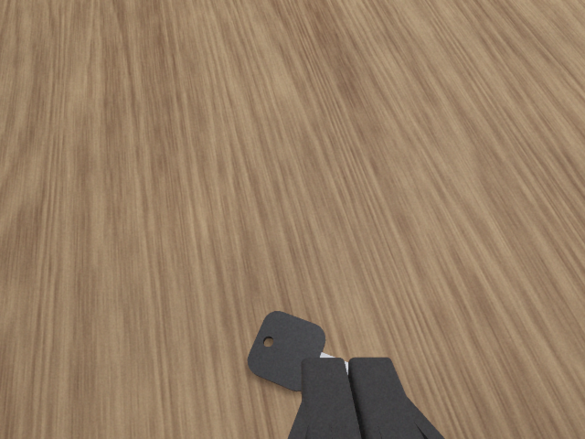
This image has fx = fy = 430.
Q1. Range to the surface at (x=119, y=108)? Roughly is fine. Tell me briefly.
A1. Roughly 23 centimeters from the viewpoint.

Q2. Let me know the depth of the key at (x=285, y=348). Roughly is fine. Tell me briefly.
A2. 16 centimeters.

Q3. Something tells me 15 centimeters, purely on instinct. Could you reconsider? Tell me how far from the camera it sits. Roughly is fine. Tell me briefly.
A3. 16 centimeters, roughly.

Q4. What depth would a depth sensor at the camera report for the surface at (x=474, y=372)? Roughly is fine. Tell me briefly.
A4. Somewhere near 15 centimeters.

